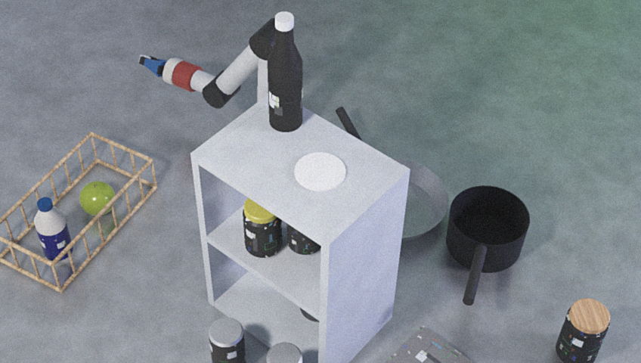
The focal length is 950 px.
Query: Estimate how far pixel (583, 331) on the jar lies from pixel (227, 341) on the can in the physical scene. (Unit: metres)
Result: around 0.7 metres
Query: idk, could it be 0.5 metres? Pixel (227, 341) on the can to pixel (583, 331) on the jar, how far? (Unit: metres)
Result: around 0.7 metres
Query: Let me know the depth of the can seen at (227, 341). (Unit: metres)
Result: around 1.8 metres
